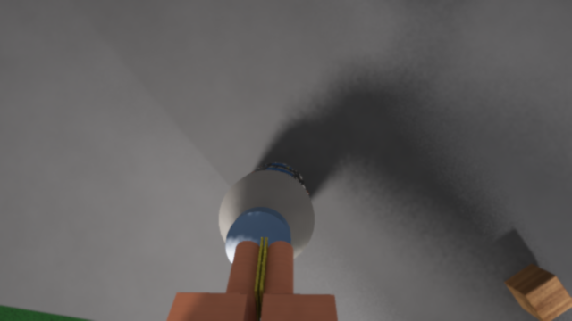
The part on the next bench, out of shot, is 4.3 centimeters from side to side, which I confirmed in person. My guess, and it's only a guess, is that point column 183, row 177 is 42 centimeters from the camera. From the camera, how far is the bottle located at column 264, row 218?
The bottle located at column 264, row 218 is at a depth of 15.7 centimeters.
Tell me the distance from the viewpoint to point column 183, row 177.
The distance between the lens and point column 183, row 177 is 33.3 centimeters.
